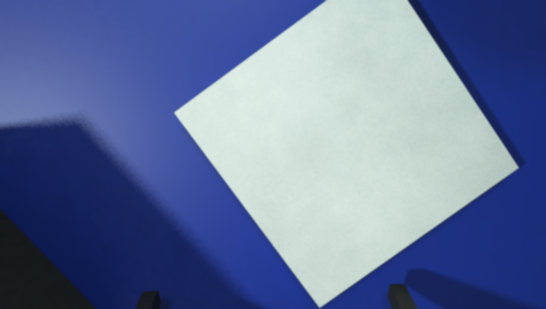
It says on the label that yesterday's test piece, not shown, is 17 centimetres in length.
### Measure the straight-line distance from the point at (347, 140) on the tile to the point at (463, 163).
4 centimetres.

